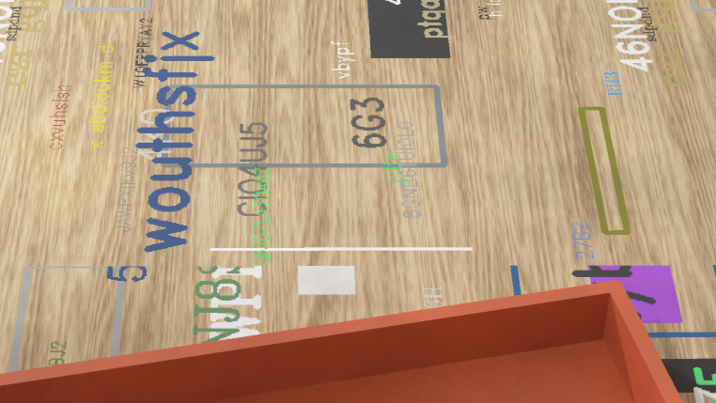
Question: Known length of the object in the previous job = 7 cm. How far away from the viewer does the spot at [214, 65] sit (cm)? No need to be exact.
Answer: About 109 cm.

